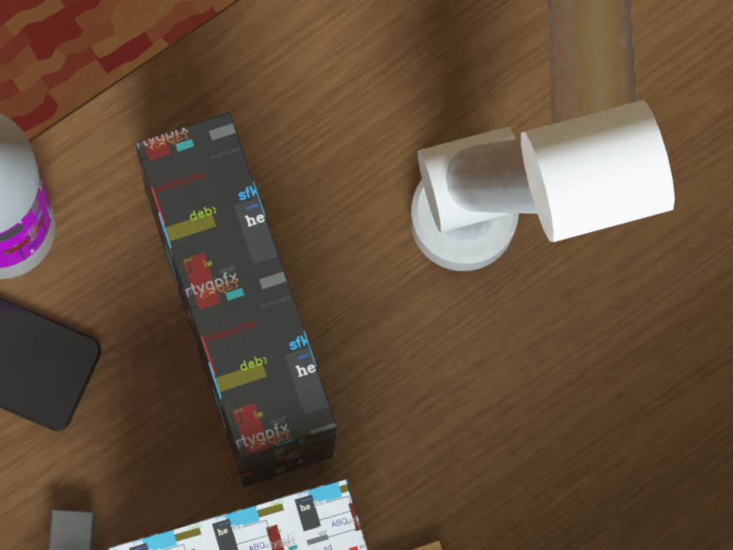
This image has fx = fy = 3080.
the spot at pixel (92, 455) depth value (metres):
2.1
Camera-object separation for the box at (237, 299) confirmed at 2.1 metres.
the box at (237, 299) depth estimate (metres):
2.1
